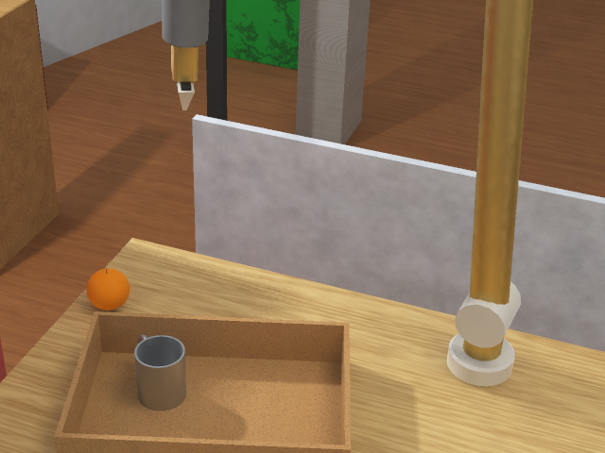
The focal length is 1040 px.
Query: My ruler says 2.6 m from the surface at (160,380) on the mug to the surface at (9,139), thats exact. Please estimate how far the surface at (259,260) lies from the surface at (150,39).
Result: 3.94 m.
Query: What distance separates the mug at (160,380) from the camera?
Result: 1.96 m.
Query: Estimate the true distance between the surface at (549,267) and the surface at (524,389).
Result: 0.57 m.
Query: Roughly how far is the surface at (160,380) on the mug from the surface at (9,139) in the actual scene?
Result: 2.6 m.
